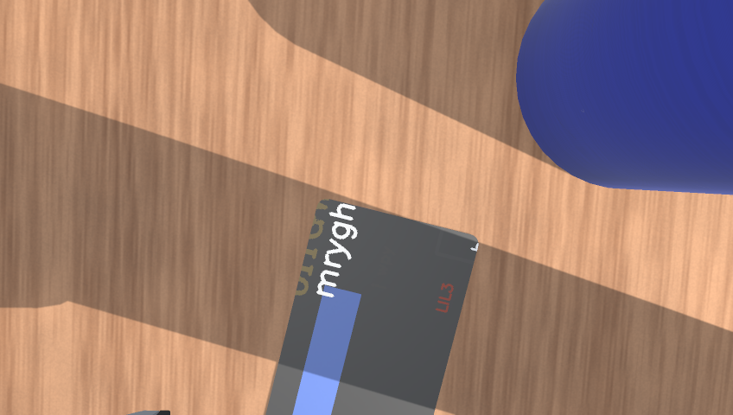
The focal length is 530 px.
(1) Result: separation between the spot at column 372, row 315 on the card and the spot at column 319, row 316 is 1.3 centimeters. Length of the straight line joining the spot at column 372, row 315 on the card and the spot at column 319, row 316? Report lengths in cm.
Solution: 1.3 centimeters
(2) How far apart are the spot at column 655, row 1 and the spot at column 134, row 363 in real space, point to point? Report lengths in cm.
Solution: 13.1 centimeters
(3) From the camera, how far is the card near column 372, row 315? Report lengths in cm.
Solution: 13.1 centimeters
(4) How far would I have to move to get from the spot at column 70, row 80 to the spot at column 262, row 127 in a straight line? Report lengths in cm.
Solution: 4.7 centimeters
